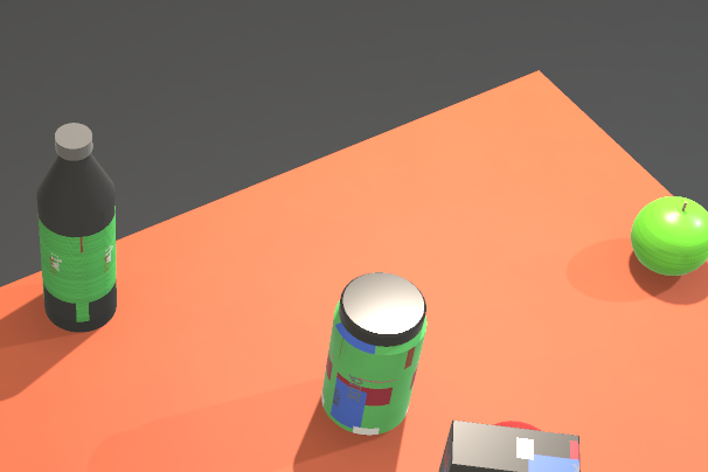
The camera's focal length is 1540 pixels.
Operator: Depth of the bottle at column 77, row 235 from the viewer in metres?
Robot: Approximately 1.27 m
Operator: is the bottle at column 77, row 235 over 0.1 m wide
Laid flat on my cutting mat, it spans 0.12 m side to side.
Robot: Yes
